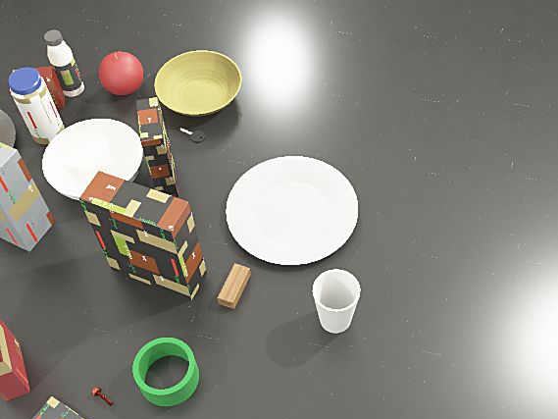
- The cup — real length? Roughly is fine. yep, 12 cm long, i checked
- 12 cm
